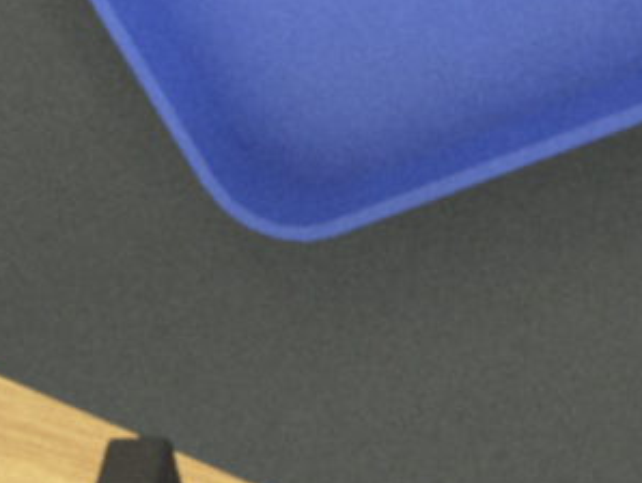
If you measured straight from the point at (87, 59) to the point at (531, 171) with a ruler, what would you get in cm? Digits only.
12.3
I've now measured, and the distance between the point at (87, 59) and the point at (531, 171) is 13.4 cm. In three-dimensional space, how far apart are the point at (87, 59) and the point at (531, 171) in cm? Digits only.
13.4
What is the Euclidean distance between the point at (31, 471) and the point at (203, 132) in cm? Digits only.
18.3
